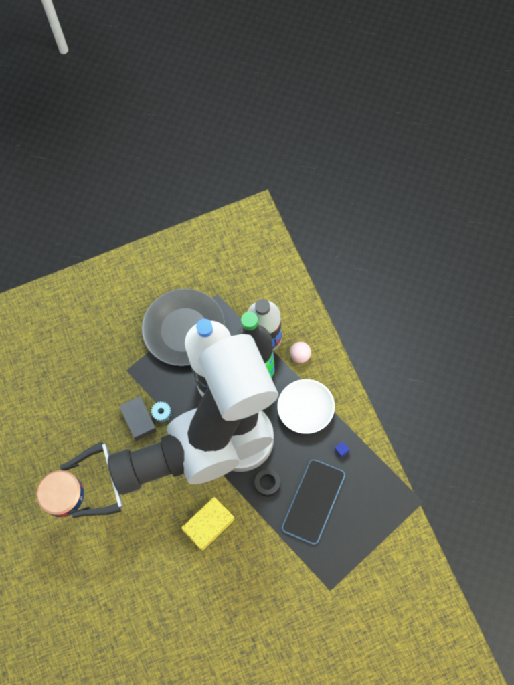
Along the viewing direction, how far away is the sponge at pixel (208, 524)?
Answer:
2.04 m
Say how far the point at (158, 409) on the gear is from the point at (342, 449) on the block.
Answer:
0.39 m
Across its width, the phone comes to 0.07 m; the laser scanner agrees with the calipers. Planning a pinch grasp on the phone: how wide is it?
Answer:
0.07 m
